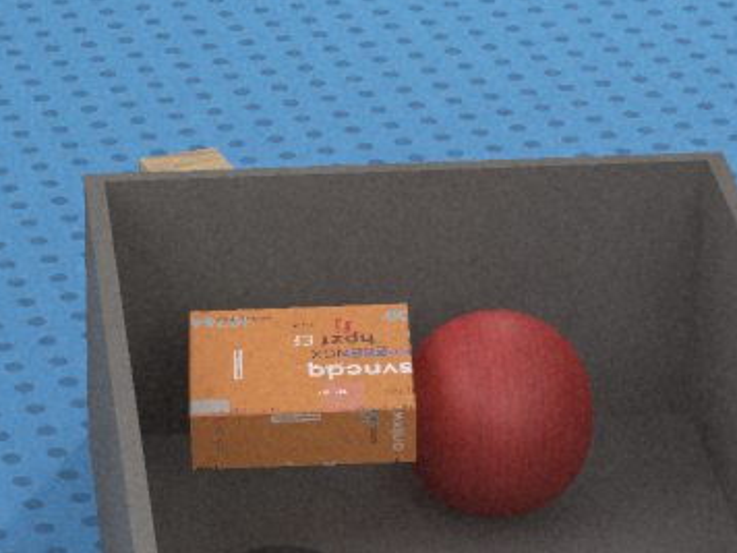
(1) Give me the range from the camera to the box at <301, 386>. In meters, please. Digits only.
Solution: 1.48
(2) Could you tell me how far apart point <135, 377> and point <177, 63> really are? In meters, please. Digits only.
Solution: 0.4
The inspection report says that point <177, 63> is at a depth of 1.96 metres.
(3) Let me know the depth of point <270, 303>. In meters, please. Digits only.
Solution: 1.59
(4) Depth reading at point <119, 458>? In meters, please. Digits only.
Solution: 1.37
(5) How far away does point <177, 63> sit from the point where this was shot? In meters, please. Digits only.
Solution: 1.96
